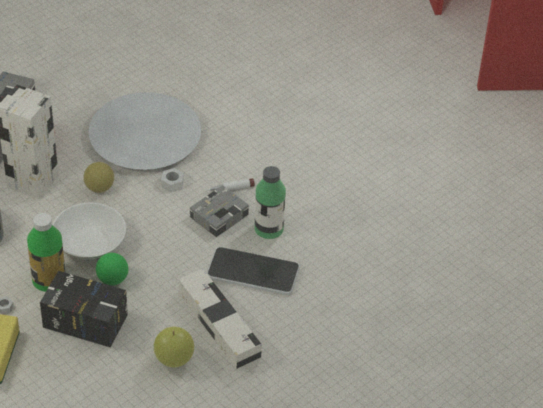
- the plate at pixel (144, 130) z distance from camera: 2.89 m.
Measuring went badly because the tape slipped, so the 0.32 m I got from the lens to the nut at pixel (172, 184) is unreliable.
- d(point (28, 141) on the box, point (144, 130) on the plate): 0.3 m.
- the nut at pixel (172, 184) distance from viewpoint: 2.78 m.
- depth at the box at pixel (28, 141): 2.66 m.
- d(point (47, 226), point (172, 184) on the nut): 0.33 m.
